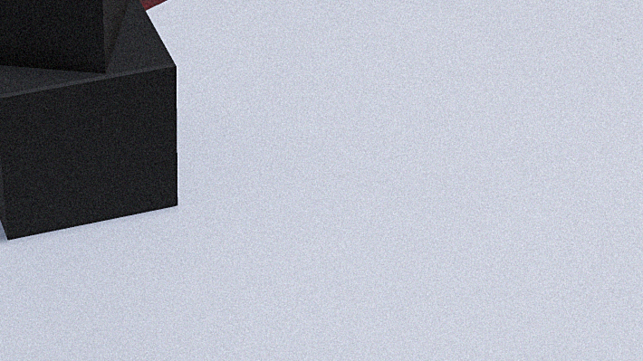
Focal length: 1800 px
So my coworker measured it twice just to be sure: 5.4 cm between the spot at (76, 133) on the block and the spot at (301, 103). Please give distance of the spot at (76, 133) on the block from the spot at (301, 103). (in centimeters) 5.4
